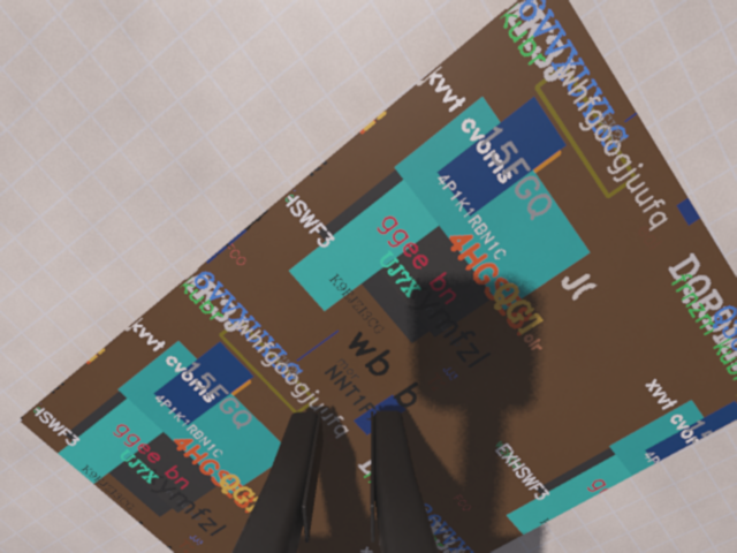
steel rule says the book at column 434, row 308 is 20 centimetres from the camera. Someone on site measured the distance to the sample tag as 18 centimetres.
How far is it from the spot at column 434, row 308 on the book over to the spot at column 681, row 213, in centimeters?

about 10 cm

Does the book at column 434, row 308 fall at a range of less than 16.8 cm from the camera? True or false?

false

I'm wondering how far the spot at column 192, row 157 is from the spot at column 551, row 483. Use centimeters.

about 21.7 cm

